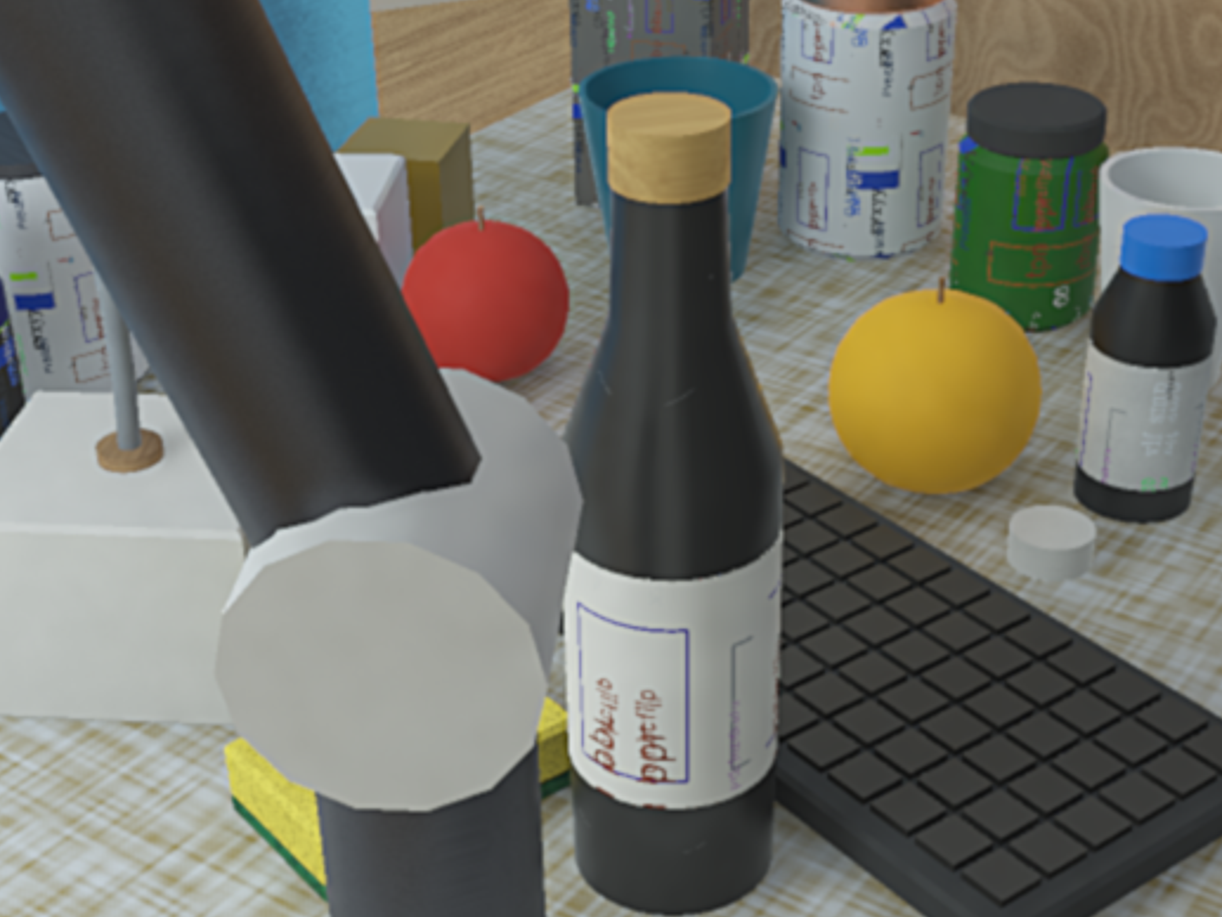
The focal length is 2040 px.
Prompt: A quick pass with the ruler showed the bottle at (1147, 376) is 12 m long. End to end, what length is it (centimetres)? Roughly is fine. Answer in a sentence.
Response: It looks closer to 12 cm, so I'd double-check that 12 m.

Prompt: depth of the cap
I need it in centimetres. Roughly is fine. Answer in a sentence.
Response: Its depth is about 73 cm.

